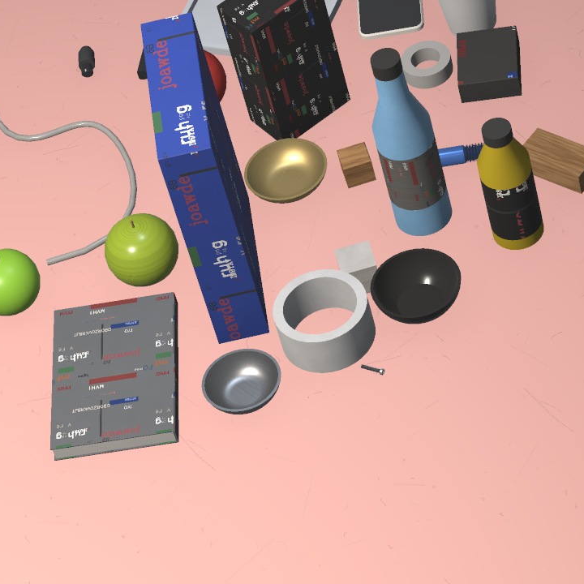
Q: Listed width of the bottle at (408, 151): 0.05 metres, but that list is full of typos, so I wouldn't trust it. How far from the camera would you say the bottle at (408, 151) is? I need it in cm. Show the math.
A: Physical size ≈ 5.8 cm
Edges: (377, 148), (433, 134)
Size in pixels = √((433 - 377)² + (148 - 134)²) = 58 px
Focal length ≈ 3190 px
Depth = focal length · physical size / size in pixels = 3190 · 5.8 / 58 = 319.0 cm
